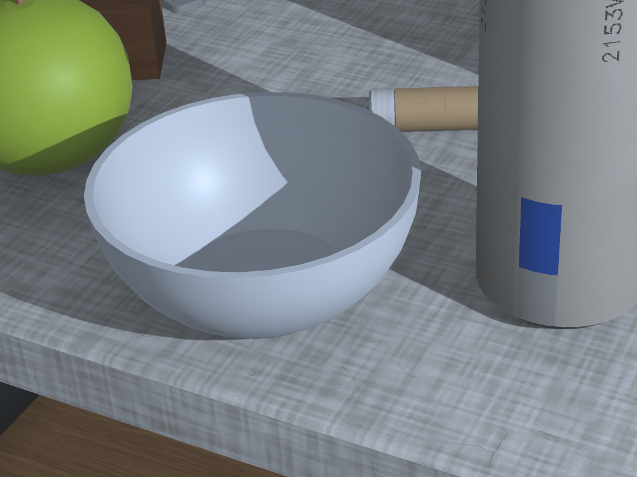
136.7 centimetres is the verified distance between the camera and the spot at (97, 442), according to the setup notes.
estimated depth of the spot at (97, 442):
136.7 centimetres.
